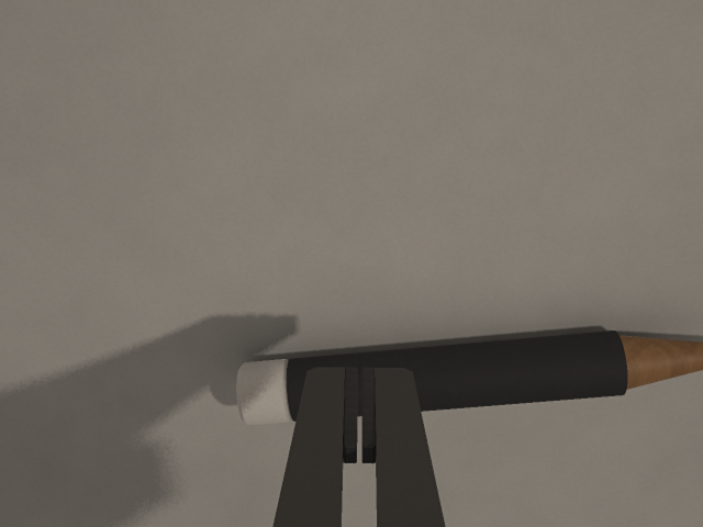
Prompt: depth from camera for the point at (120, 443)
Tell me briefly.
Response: 20.1 cm from the camera.

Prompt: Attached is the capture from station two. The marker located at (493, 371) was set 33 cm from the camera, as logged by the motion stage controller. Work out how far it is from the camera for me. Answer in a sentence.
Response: No need to estimate: it's 33 cm.

